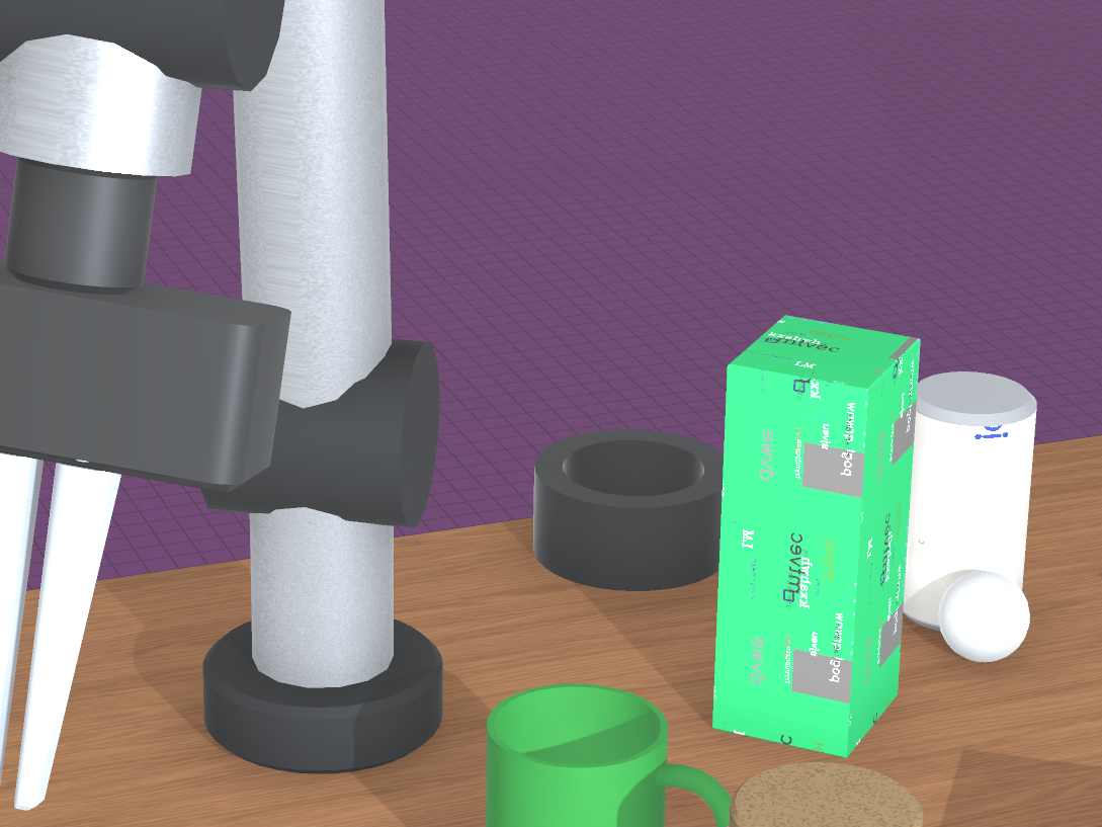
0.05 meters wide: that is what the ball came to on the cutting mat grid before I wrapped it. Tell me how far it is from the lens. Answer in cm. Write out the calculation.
Physical size ≈ 5.0 cm, as given
Edges: (938, 616), (1029, 616)
Apparent size = 1029 - 938 = 91 px
Focal length ≈ 3390 px
Depth = focal length × physical size / apparent size = 3390 × 5.0 / 91 = 186.3 cm
